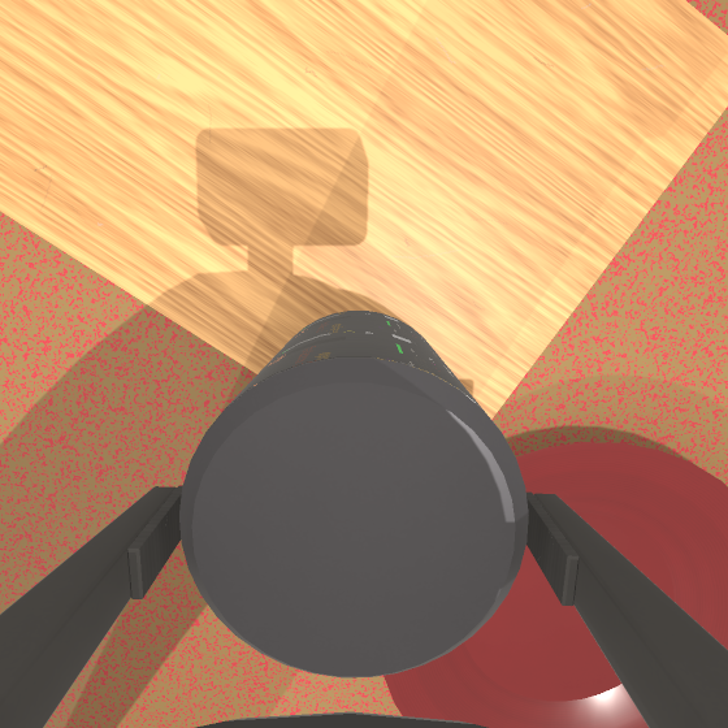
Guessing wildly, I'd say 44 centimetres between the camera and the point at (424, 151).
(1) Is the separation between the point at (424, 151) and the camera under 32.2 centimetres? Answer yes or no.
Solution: Yes
